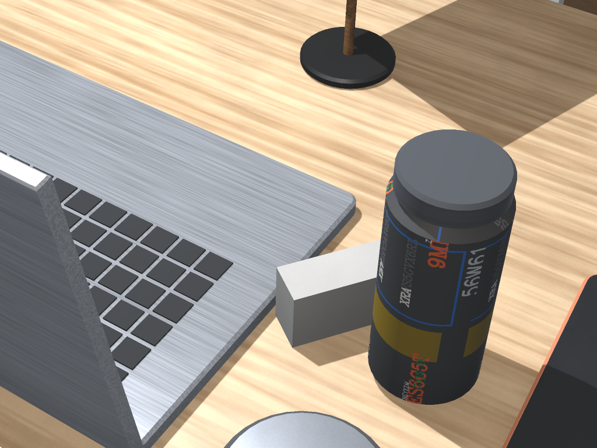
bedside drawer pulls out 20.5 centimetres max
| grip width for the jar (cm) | 5.8 |
